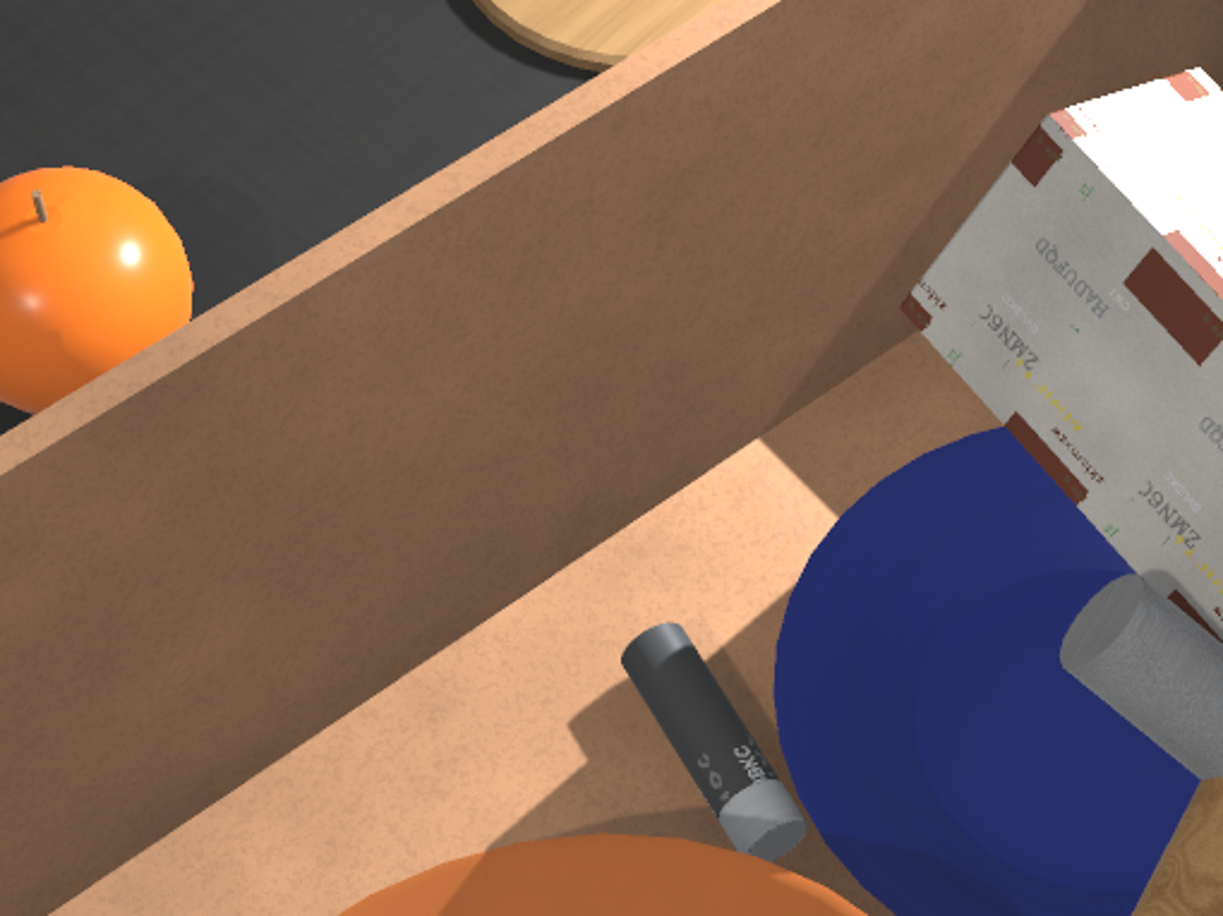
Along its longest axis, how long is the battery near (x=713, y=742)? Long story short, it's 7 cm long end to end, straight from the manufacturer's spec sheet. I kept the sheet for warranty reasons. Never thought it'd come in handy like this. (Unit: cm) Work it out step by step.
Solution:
True size ≈ 7.0 cm (as stated)
So the length is 7.0 cm.
